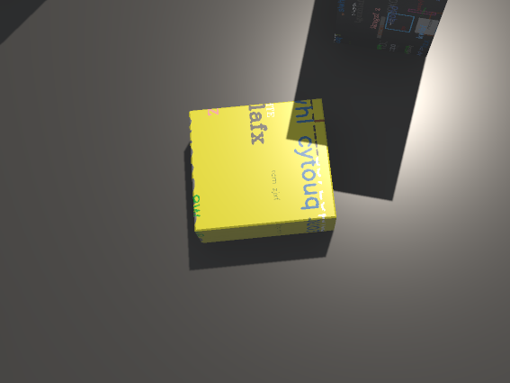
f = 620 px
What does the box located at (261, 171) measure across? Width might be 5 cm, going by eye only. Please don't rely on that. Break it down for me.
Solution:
Depth ≈ 33.8 cm
Edges: (192, 177), (329, 164)
Span in pixels = √((329 - 192)² + (177 - 164)²) = 138 px
True span = depth · span in pixels / focal length = 33.8 · 138 / 620 = 7.5 cm
